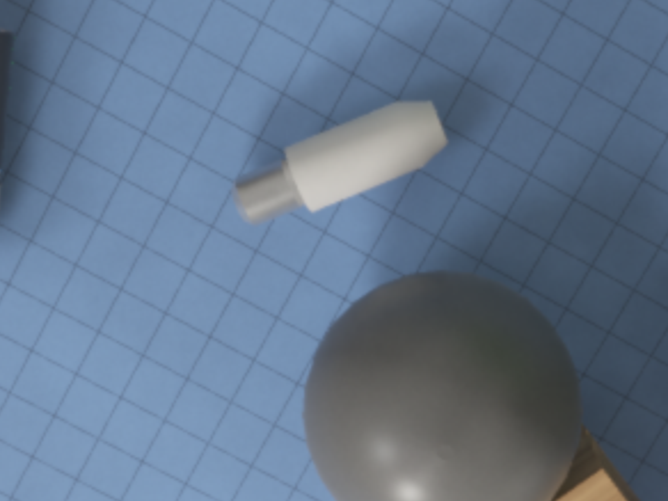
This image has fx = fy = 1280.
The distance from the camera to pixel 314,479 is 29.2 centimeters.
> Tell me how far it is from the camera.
29.2 centimeters
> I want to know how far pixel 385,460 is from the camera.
23.4 centimeters
